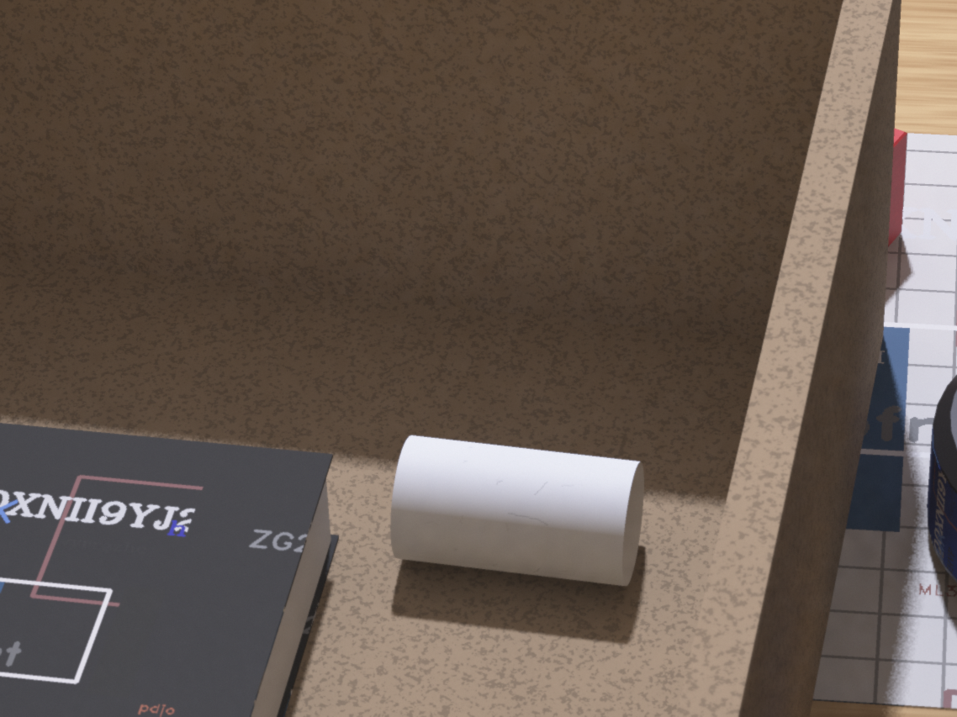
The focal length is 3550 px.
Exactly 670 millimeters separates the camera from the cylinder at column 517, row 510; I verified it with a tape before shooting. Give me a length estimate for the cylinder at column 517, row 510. approximately 48 millimeters
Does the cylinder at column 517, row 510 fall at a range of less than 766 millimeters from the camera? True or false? true
